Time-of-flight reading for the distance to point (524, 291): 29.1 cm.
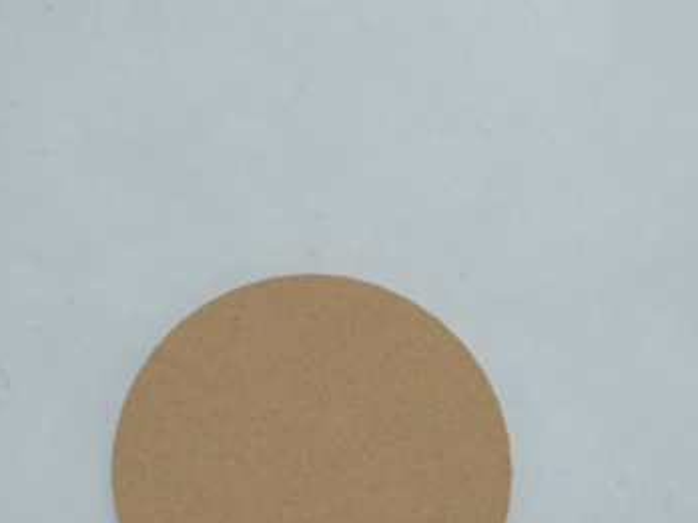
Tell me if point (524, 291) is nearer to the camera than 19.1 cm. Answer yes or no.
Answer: No
